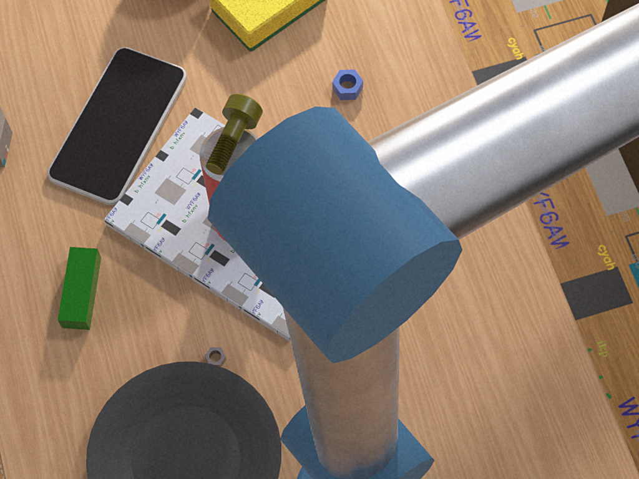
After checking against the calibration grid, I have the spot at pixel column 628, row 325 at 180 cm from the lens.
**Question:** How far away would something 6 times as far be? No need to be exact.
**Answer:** 1080 cm

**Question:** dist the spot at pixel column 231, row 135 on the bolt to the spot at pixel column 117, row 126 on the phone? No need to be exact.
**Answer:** 22 cm

